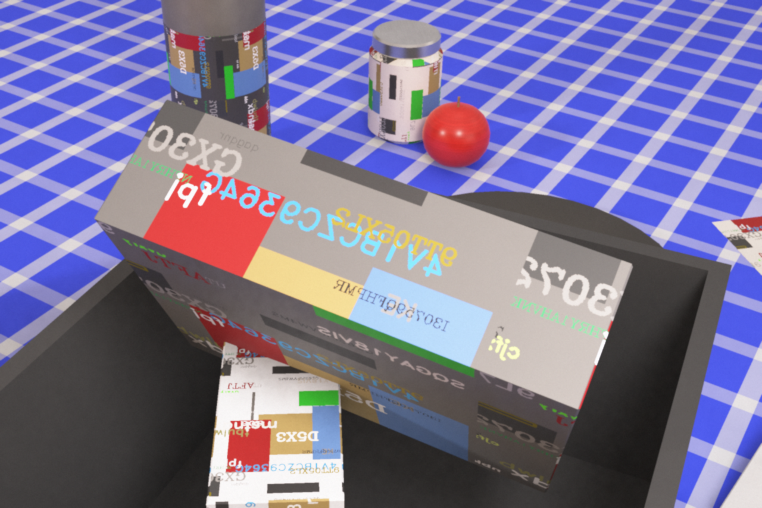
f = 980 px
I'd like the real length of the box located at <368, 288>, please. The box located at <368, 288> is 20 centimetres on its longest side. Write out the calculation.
Physical size ~ 20.0 cm (as stated)
There's nothing to calculate: the length is 20.0 cm.
